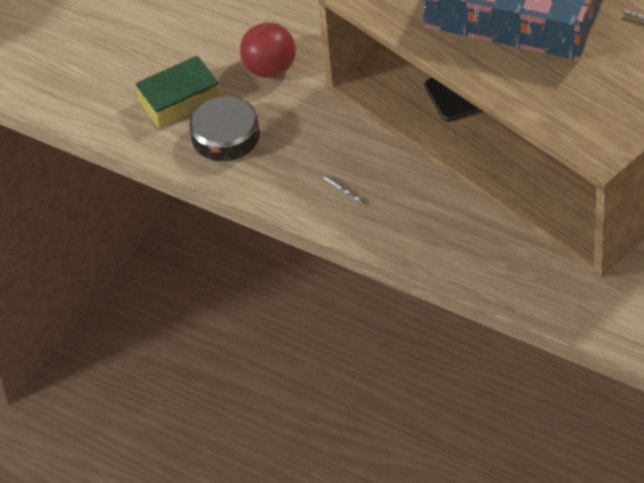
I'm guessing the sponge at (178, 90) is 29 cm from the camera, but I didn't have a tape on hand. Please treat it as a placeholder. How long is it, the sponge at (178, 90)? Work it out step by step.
Distance from the camera ≈ 272.2 cm
Edges: (144, 107), (211, 74)
Size in the image = sqrt((211 - 144)^2 + (107 - 74)^2) = 75 px
Focal length ≈ 2180 px
Physical size = distance from the camera * size in the image / focal length = 272.2 * 75 / 2180 = 9.4 cm
